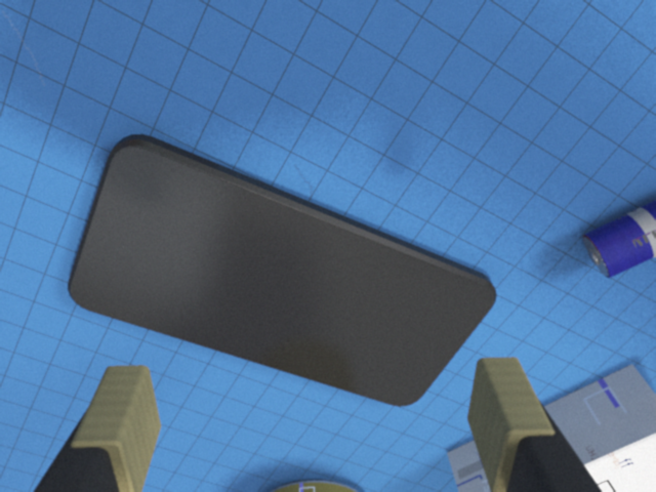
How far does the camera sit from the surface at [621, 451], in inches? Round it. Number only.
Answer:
9
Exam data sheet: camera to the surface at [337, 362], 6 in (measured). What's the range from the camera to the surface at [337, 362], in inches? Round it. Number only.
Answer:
6
